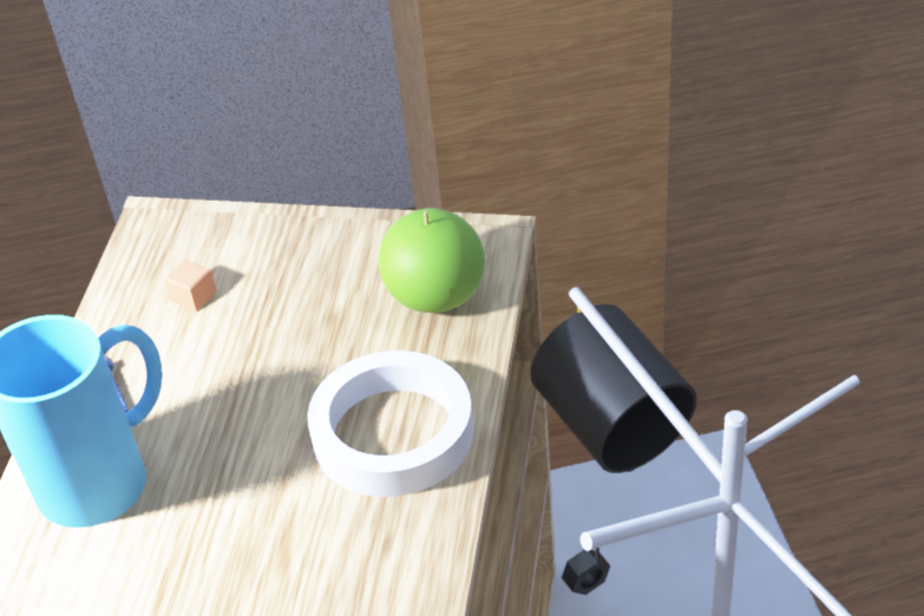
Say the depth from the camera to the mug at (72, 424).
About 34 in from the camera.
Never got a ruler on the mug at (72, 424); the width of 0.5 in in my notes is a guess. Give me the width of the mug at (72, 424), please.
Somewhere near 4.2 in.
